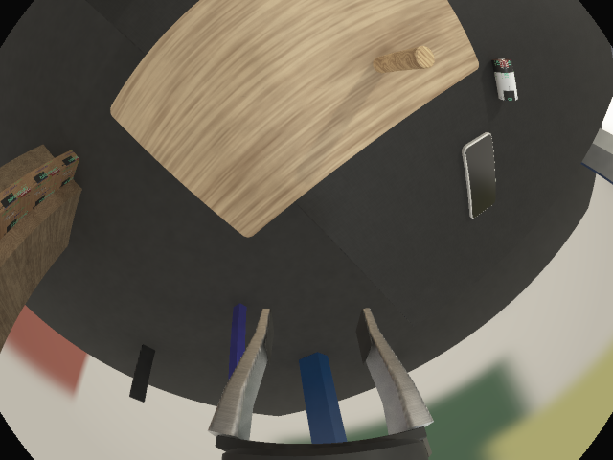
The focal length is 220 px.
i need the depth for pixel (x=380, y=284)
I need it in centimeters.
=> 38 cm
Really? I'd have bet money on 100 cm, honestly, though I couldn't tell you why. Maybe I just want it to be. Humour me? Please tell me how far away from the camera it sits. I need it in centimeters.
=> 38 cm
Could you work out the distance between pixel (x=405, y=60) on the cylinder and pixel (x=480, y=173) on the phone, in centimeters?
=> 24 cm
